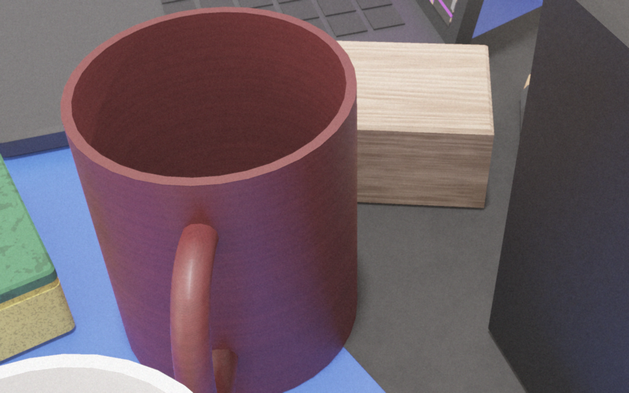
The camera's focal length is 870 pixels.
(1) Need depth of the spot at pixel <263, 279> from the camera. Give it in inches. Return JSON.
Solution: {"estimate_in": 9.7}
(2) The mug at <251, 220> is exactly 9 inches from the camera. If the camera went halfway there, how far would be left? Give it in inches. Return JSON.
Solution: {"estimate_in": 4.5}
